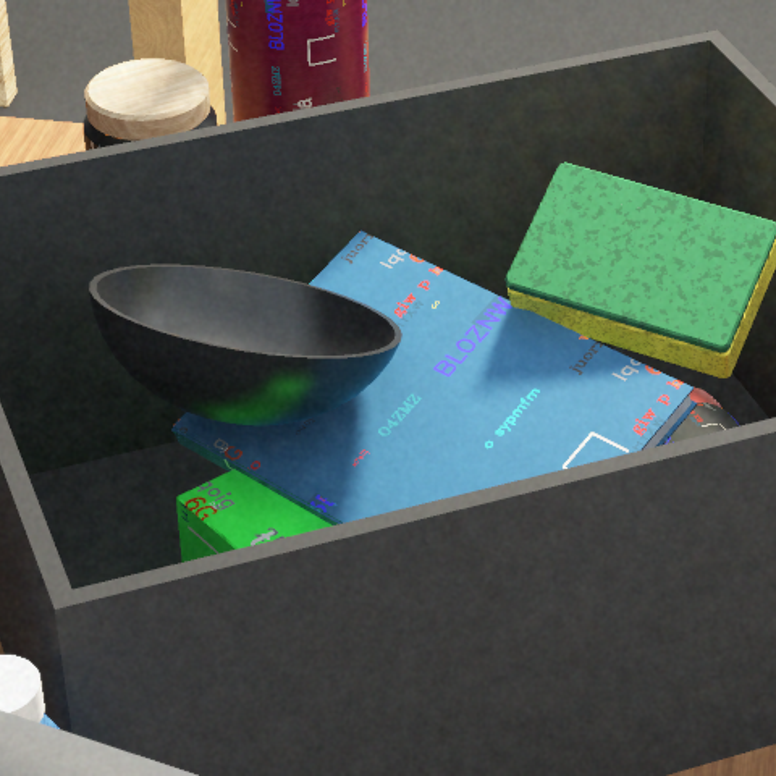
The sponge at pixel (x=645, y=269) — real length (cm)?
10.6 centimetres
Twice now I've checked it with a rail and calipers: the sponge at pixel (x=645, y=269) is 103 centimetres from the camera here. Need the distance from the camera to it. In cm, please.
103 centimetres
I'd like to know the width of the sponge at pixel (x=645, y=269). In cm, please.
7.1 centimetres
